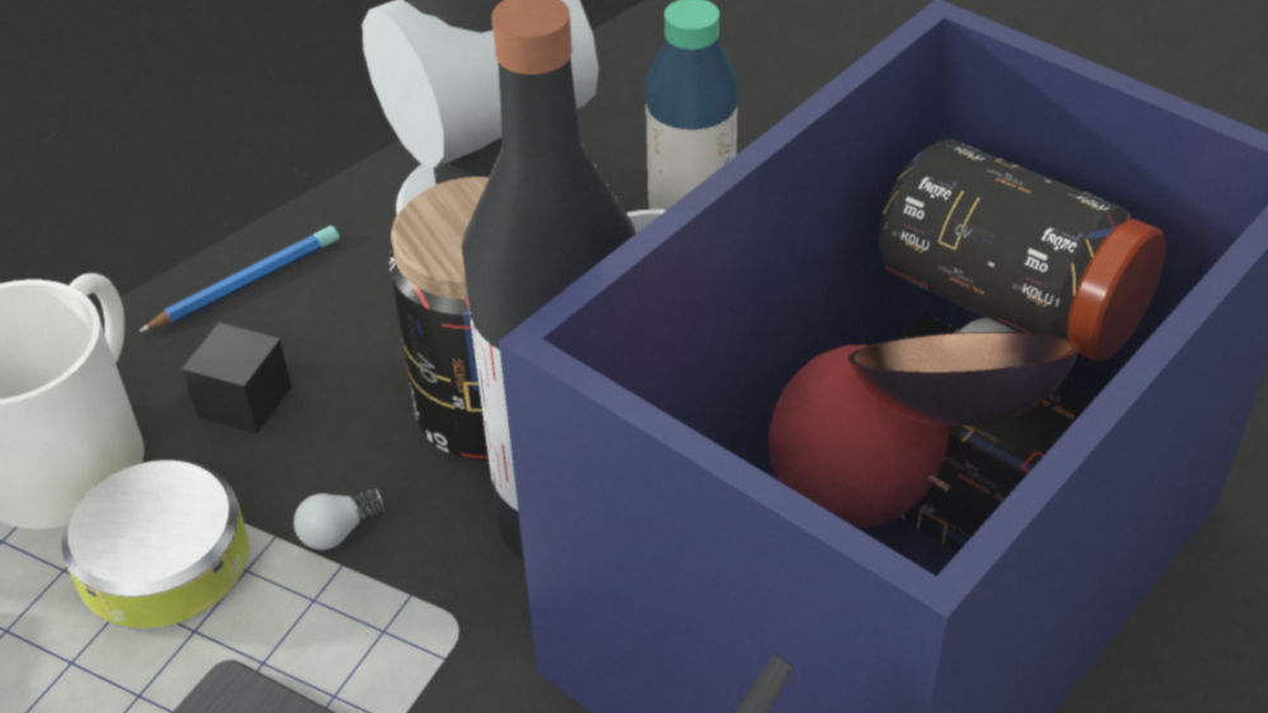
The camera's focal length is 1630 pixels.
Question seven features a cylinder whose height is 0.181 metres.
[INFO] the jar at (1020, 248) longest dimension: 0.125 metres.
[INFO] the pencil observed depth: 0.96 metres.
